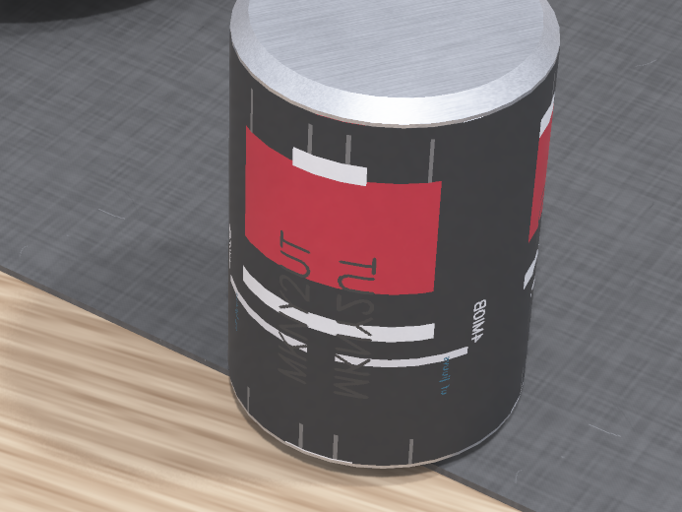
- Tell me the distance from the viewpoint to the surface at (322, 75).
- 52.8 centimetres
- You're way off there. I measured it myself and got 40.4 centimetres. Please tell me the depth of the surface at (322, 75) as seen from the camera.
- 40.4 centimetres
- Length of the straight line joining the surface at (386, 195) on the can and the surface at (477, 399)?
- 5.5 centimetres
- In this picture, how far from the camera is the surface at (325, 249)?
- 41.9 centimetres
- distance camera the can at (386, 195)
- 40.9 centimetres
